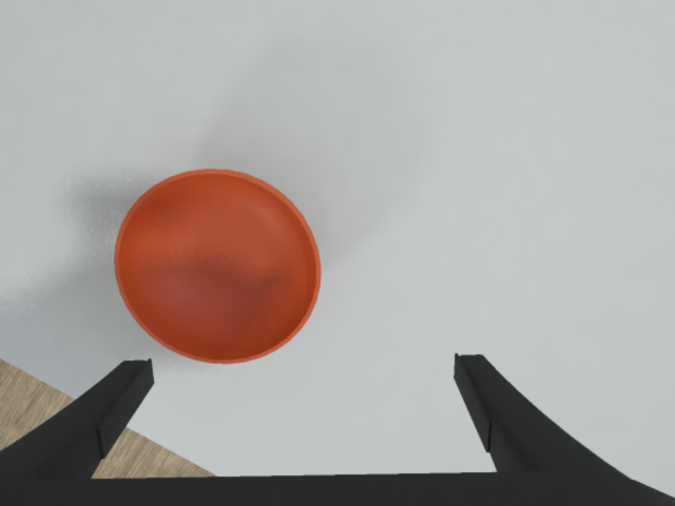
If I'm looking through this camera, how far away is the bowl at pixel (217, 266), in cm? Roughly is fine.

Roughly 38 cm from the viewpoint.

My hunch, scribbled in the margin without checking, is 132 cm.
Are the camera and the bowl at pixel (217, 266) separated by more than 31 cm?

Yes

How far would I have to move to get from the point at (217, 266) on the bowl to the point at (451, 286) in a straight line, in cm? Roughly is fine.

Estimated: 17 cm.

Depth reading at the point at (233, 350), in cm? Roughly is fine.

36 cm.

